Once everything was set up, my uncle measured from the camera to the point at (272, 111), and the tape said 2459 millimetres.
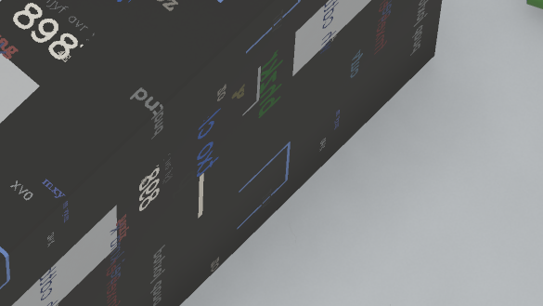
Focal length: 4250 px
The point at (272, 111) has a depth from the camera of 2459 millimetres.
